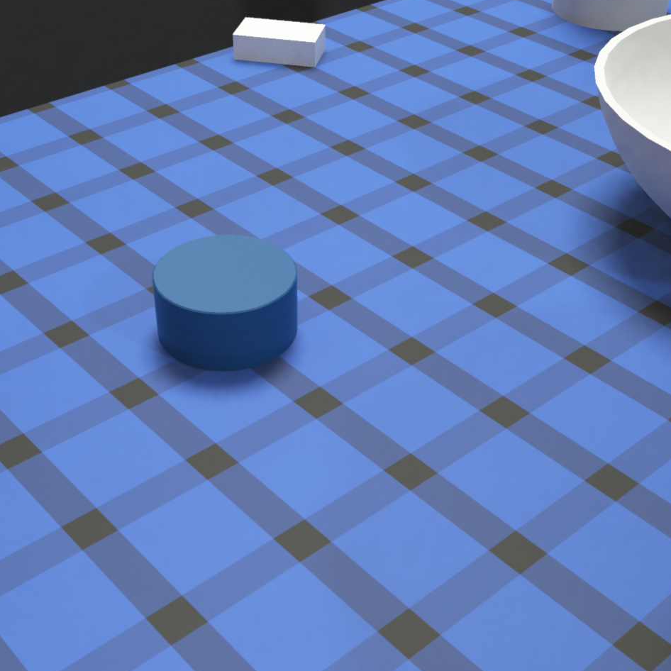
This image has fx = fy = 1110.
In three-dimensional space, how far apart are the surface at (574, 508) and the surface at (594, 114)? 227 millimeters
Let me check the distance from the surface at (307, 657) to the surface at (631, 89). 245 millimeters
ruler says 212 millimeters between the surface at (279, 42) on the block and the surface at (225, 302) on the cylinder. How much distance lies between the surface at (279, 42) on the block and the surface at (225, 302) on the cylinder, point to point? 212 millimeters
